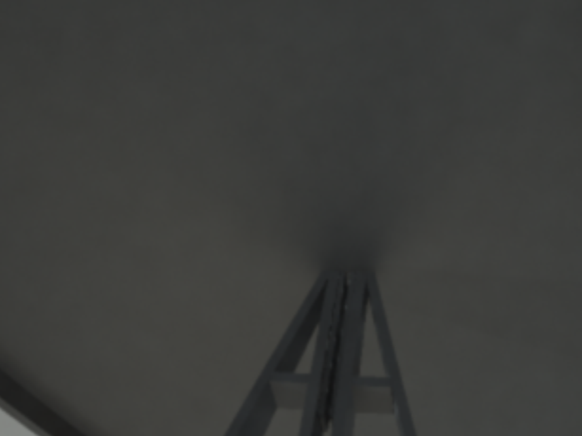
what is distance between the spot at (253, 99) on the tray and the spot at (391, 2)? 3 cm.
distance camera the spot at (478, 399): 20 cm.
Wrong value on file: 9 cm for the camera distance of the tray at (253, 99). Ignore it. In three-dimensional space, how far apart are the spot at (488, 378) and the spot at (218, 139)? 10 cm.
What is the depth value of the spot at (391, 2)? 12 cm.
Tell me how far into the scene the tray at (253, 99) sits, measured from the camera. 13 cm.
